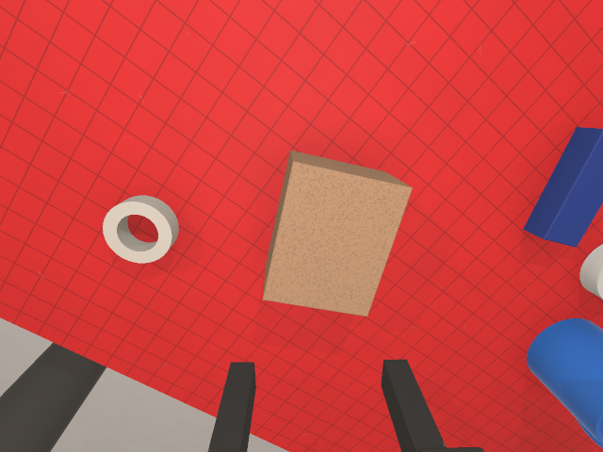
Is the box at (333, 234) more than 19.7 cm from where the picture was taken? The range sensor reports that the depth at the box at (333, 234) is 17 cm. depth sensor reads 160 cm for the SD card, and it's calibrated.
No
